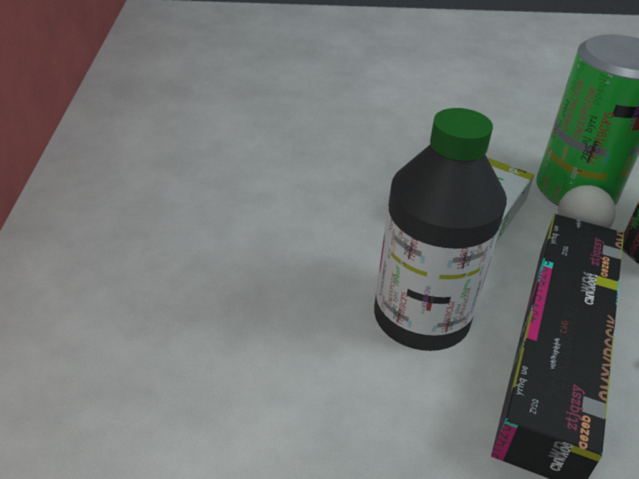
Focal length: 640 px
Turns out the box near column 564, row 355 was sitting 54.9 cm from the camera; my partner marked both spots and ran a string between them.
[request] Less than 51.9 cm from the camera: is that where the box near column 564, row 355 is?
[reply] no
